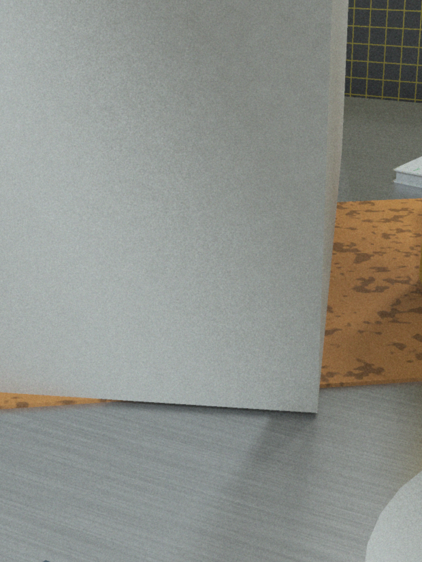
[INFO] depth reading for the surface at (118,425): 36 centimetres
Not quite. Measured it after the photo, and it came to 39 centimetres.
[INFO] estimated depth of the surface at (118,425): 39 centimetres
